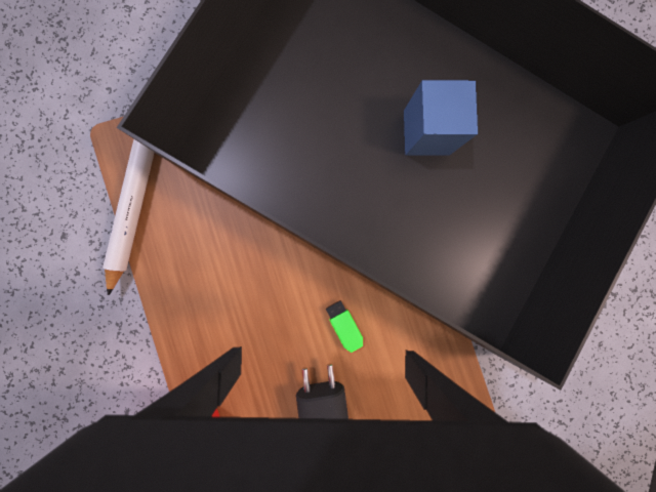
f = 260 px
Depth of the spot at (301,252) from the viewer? ~21.2 cm
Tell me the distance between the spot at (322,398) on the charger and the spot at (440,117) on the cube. ~21.3 cm
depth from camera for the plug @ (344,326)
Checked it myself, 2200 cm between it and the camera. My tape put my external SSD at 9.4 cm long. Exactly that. That 2200 cm doesn't fit this picture. I'd estimate 20.4 cm.
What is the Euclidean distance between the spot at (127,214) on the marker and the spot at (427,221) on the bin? ~23.2 cm
